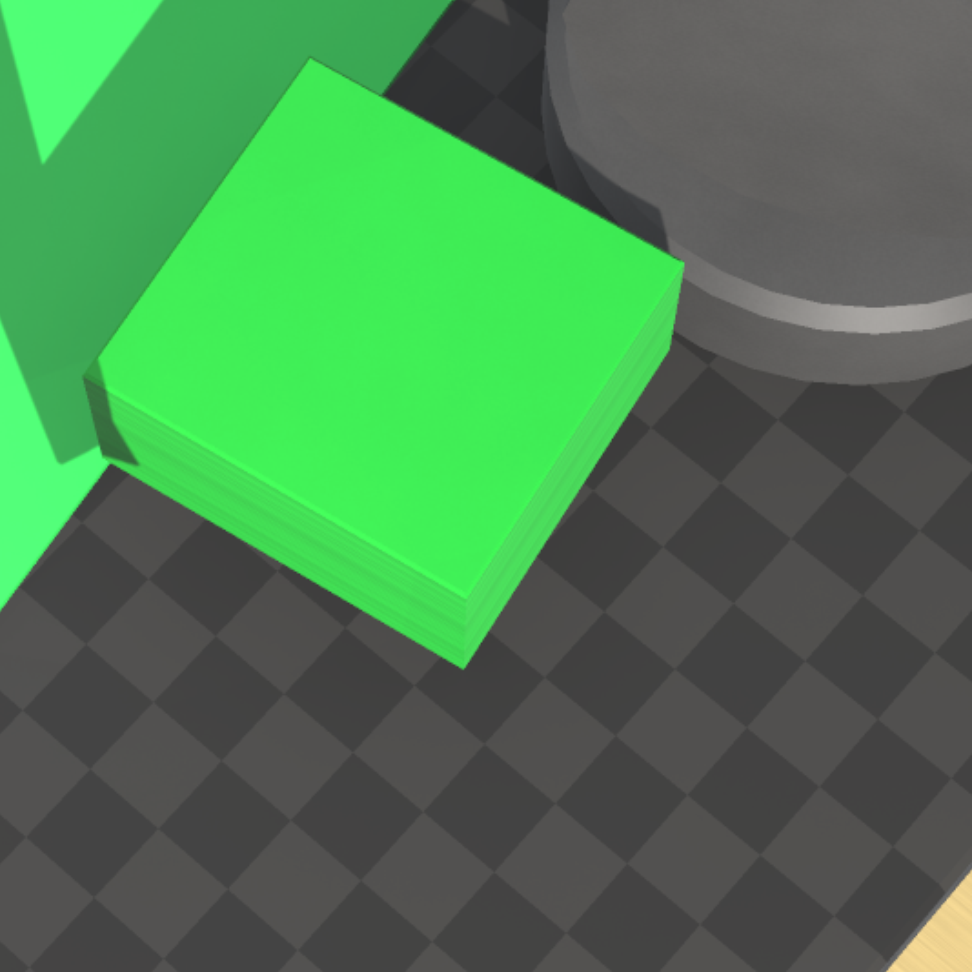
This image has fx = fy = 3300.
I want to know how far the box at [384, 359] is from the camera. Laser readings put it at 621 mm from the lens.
The box at [384, 359] has a depth from the camera of 621 mm.
